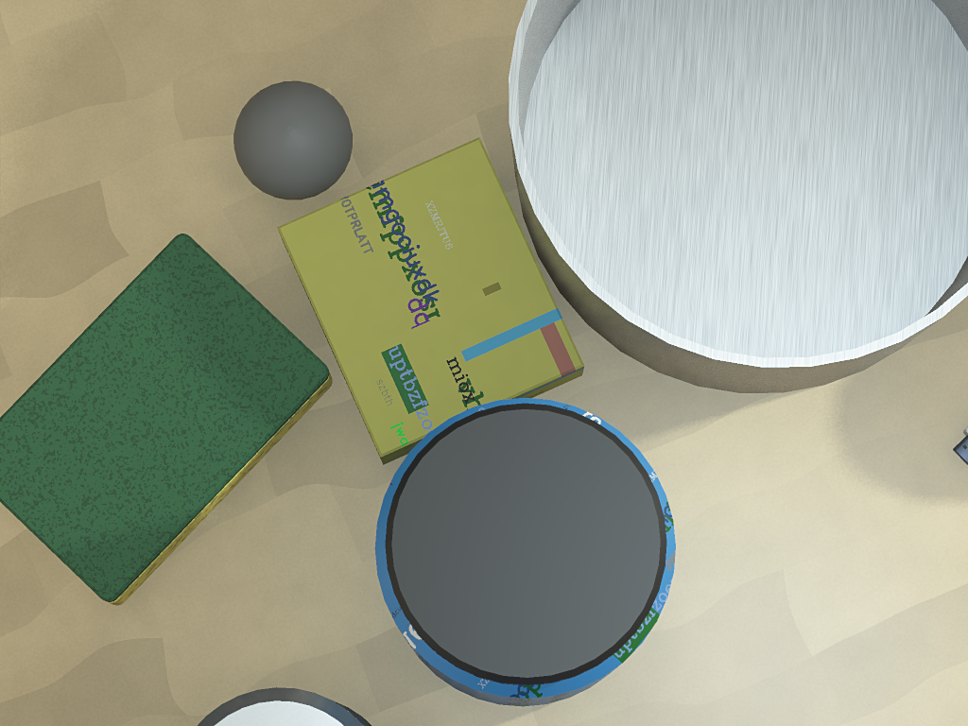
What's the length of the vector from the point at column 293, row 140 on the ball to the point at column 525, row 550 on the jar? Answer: ~0.196 m.
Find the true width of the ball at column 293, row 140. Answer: ~0.039 m.
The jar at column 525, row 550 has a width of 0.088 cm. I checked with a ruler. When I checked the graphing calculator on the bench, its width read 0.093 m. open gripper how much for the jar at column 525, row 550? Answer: That 0.088 cm doesn't fit this picture. I'd estimate 0.088 m.
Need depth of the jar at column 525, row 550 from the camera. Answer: ~0.978 m.
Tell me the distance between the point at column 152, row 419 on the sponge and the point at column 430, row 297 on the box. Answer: ~0.1 m.
